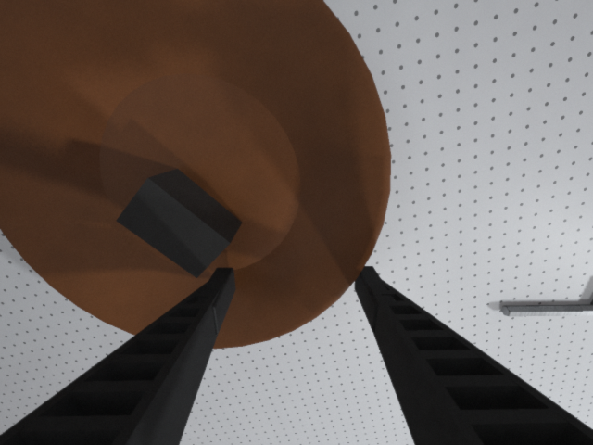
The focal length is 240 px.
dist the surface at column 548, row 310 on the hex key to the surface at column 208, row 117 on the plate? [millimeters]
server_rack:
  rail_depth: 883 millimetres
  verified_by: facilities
Roughly 232 millimetres.
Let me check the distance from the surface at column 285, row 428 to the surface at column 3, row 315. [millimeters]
Roughly 223 millimetres.
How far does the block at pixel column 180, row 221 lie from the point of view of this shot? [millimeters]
Roughly 103 millimetres.
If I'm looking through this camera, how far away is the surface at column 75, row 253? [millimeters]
Roughly 125 millimetres.
